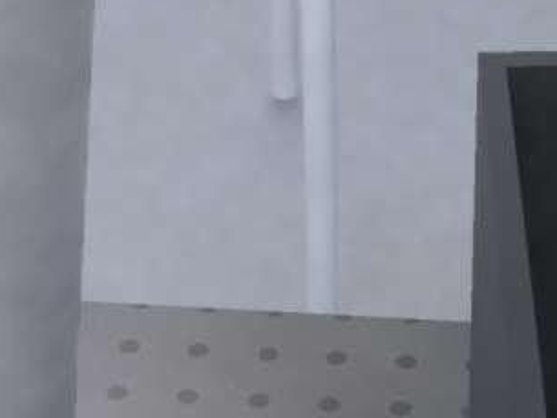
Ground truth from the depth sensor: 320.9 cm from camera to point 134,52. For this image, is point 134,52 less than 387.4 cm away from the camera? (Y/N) Y
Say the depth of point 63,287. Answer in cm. 102 cm
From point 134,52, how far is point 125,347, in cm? 172.2 cm
